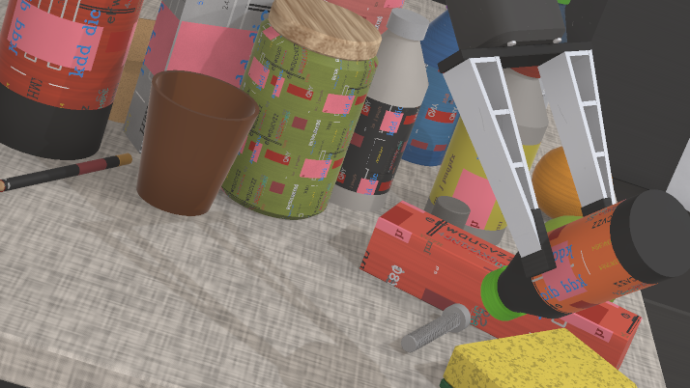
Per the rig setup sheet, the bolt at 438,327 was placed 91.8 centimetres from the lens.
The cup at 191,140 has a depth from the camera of 94.1 centimetres.
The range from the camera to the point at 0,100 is 97.5 centimetres.
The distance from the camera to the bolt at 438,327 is 91.8 centimetres.
